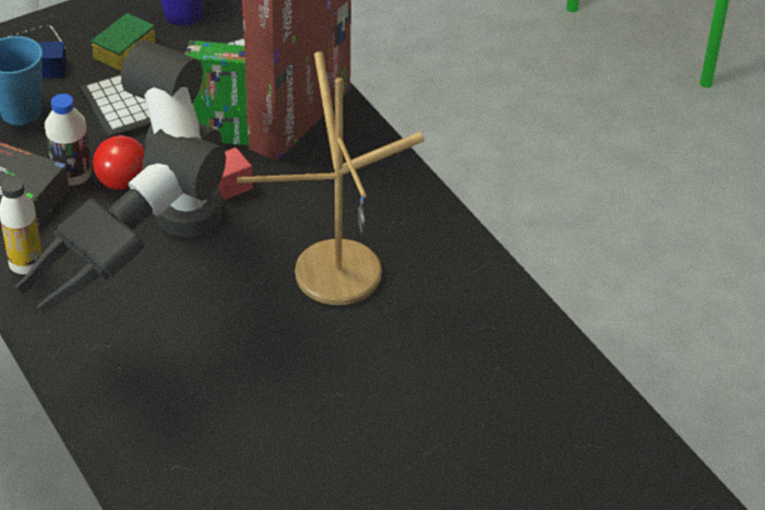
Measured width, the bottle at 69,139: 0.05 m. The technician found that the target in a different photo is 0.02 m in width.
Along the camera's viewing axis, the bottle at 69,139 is 2.2 m out.
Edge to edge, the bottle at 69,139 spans 0.05 m.
